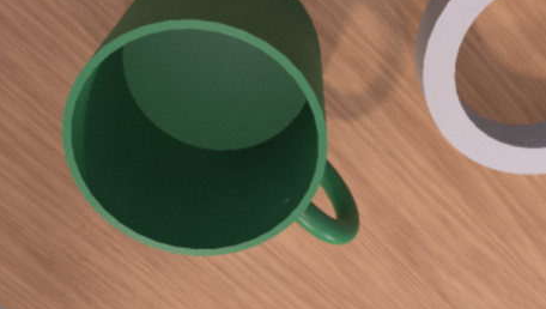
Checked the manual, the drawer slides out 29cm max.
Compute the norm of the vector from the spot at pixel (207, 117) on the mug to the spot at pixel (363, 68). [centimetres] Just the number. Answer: 7.5
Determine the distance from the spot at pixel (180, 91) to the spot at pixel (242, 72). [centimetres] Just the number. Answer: 3
